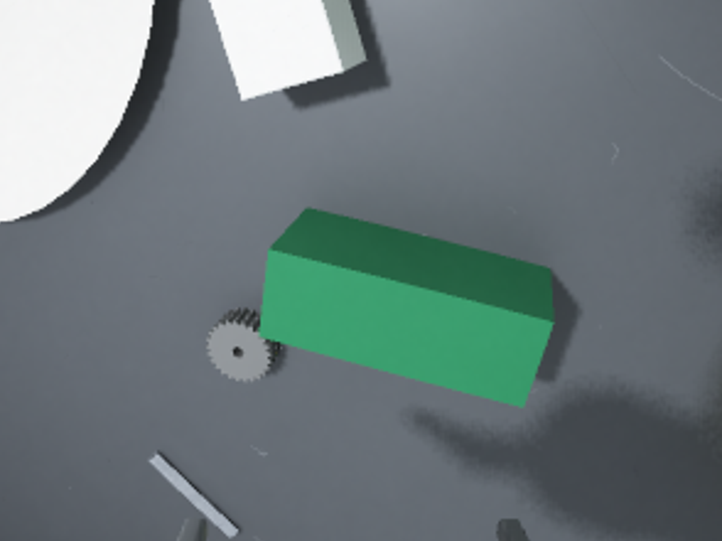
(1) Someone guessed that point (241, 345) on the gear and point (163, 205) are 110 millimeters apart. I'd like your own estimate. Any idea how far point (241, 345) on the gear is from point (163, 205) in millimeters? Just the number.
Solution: 79
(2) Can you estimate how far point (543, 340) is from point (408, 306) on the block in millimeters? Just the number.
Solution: 53
